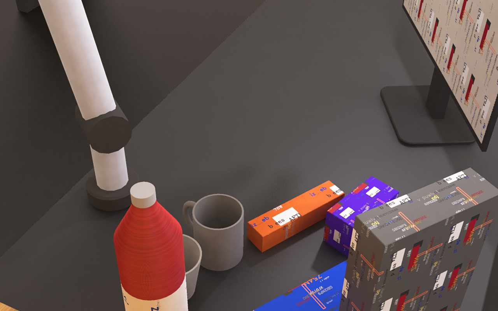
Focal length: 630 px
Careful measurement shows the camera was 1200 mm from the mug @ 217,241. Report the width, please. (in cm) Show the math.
Distance ~ 120.0 cm (your figure)
Opposite edges: (194, 239), (243, 225)
Apparent size = sqrt((243 - 194)**2 + (239 - 225)**2) = 51 px
Actual size = distance * apparent size / focal length = 120.0 * 51 / 630 = 9.7 cm
